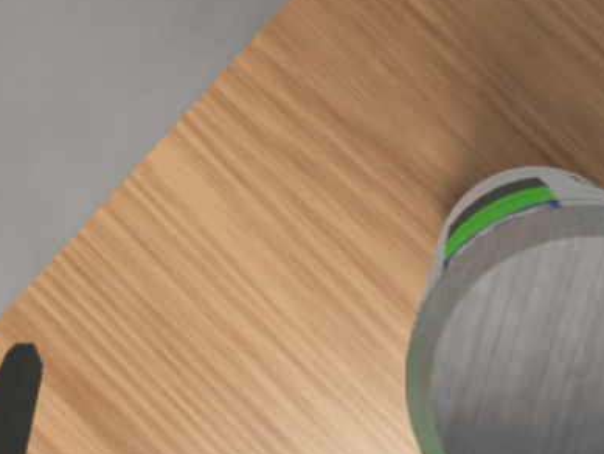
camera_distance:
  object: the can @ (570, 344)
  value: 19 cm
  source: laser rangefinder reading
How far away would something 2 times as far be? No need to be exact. 38 cm.
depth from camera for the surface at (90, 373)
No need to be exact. Roughly 41 cm.
